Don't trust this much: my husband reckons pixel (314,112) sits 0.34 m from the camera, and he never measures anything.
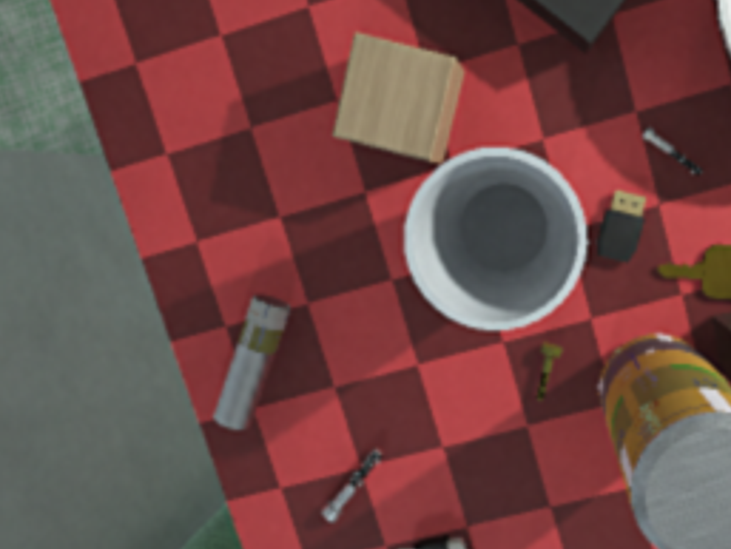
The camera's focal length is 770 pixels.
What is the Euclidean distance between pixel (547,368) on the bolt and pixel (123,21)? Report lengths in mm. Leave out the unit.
259
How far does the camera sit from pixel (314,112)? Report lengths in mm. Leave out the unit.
375
